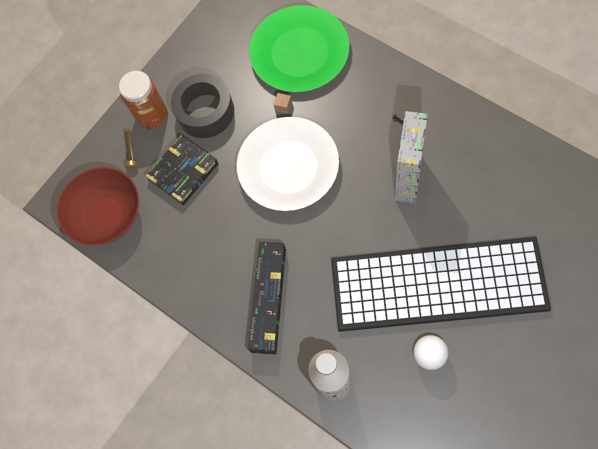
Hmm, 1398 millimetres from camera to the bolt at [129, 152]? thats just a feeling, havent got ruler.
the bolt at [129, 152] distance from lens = 1438 millimetres
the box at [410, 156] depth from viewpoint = 1211 millimetres
